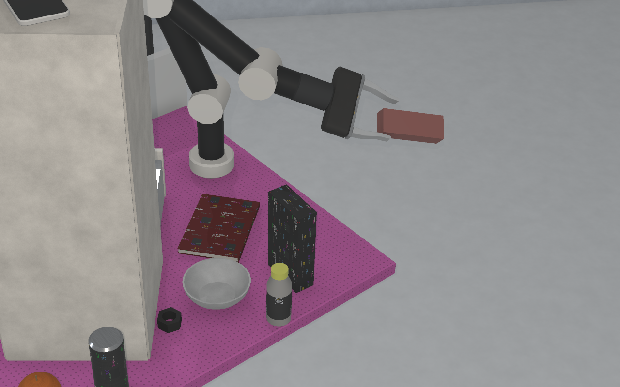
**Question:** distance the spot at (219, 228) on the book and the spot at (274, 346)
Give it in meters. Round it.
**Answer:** 1.1 m

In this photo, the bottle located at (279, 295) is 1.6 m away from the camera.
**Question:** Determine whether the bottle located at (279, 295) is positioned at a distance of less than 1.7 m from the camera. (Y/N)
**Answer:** Y

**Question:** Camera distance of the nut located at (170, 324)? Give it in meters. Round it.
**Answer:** 1.6 m

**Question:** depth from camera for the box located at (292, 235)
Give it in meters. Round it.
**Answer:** 1.6 m

